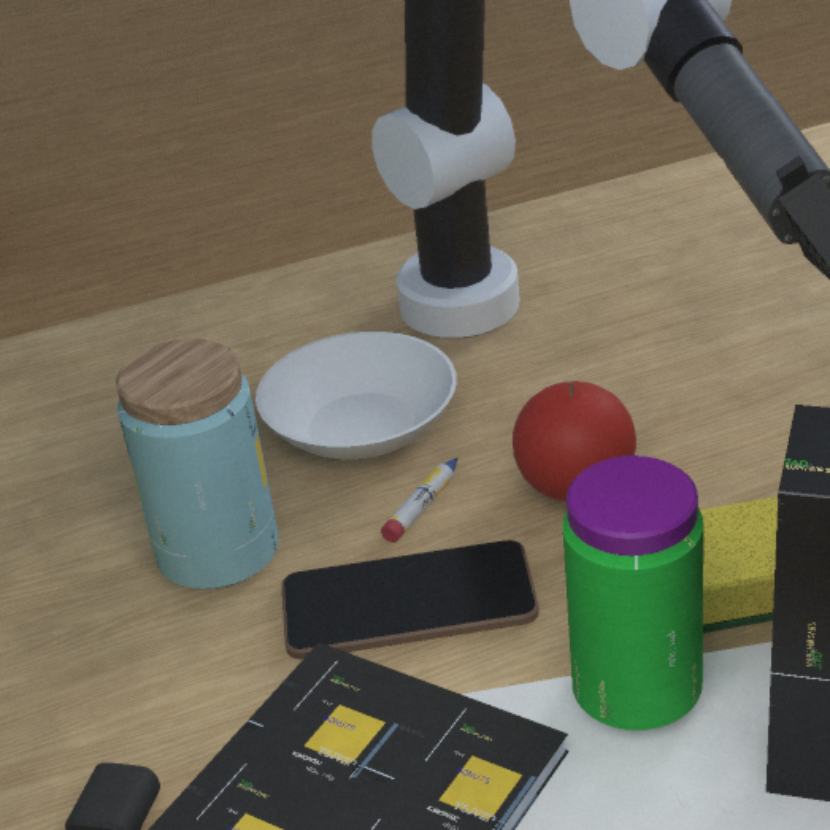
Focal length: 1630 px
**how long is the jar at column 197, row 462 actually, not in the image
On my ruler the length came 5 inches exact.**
5 inches.

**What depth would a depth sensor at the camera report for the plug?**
27 inches.

